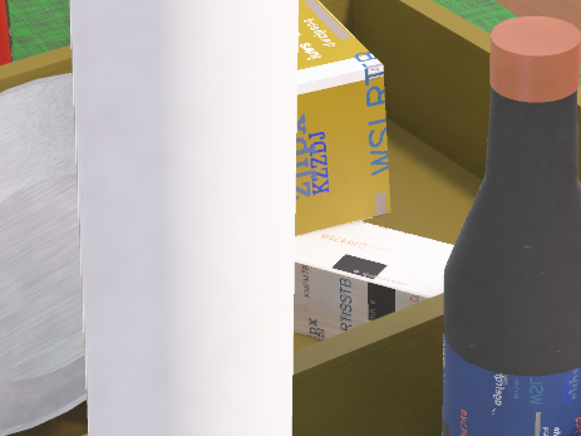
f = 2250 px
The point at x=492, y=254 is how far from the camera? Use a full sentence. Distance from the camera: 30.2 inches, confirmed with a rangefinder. The range from the camera to the point at x=492, y=254 is 30.2 inches.
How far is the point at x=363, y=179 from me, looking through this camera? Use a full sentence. Measured from the camera, the point at x=363, y=179 is 39.5 inches away.
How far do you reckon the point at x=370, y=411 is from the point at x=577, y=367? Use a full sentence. A straight line from the point at x=370, y=411 to the point at x=577, y=367 would be 5 inches long.
